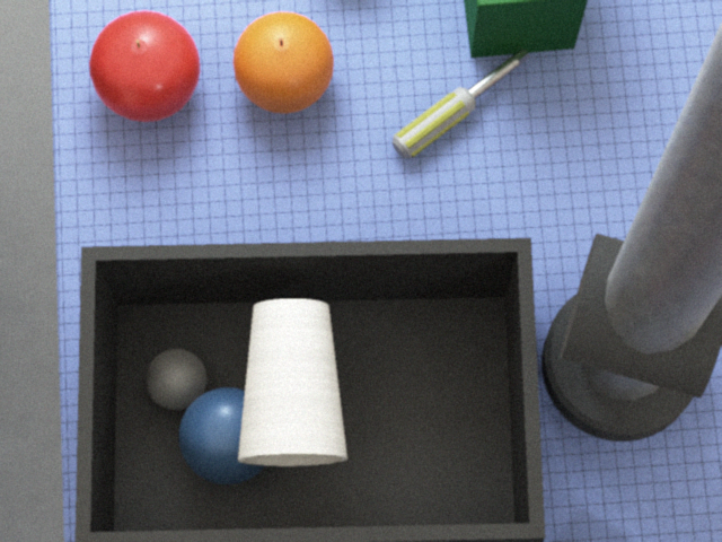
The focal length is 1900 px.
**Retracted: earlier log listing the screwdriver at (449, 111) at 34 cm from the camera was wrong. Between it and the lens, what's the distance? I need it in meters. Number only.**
1.39

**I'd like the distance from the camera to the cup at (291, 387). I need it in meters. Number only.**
1.24

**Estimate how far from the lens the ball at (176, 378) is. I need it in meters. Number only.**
1.32

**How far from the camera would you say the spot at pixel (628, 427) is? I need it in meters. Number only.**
1.32

